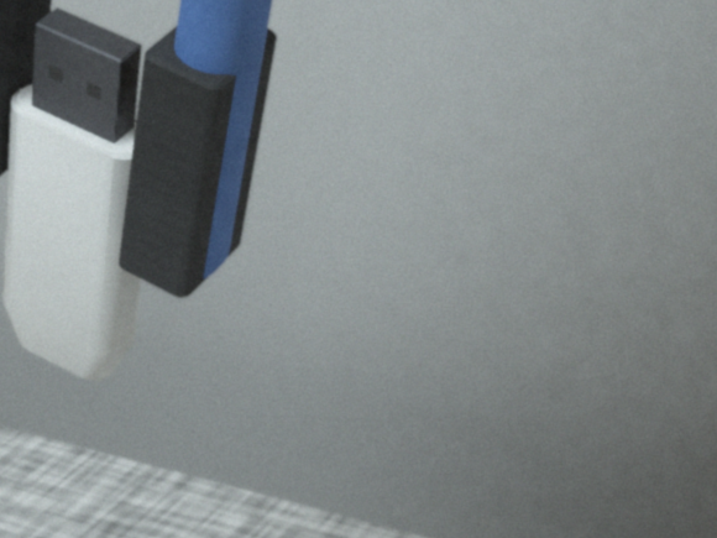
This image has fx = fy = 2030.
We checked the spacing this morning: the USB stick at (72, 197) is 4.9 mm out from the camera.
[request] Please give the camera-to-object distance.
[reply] Roughly 241 mm. The 4.9 mm figure must have the wrong number or unit.
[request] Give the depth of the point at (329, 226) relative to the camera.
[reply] 504 mm
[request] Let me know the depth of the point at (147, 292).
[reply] 539 mm
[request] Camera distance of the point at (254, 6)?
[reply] 214 mm
